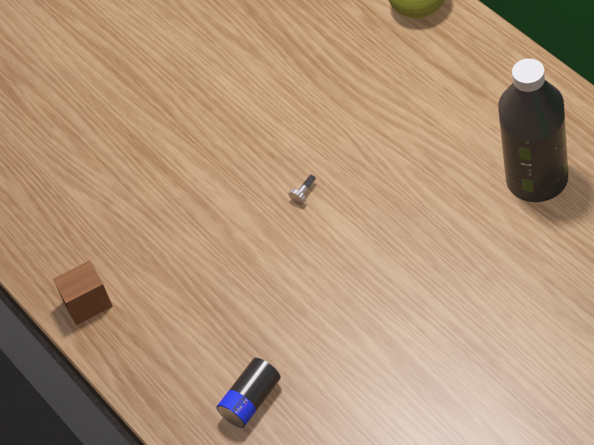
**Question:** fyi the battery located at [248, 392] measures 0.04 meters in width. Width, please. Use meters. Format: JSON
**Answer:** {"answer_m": 0.04}

